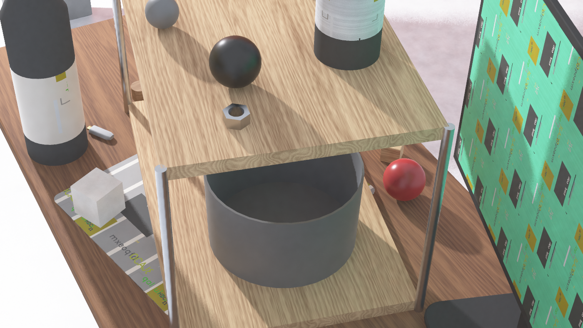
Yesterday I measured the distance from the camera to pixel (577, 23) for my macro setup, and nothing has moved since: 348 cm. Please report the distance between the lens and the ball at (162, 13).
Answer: 134 cm
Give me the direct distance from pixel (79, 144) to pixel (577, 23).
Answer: 231 cm
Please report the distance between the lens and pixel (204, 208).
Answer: 159 cm
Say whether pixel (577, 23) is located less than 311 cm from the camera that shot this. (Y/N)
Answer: N
